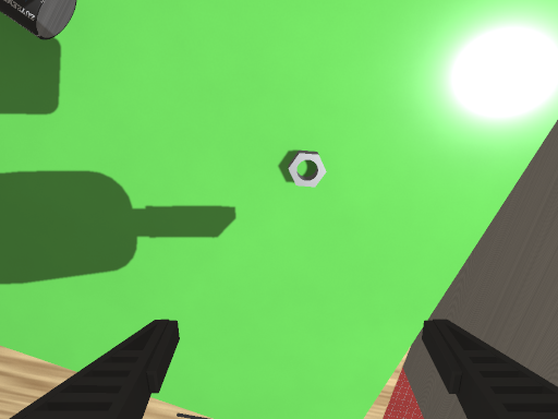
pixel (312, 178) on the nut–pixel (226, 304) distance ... 8.9 cm
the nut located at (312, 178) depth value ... 19.5 cm
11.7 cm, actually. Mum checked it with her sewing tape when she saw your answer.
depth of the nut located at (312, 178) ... 11.7 cm
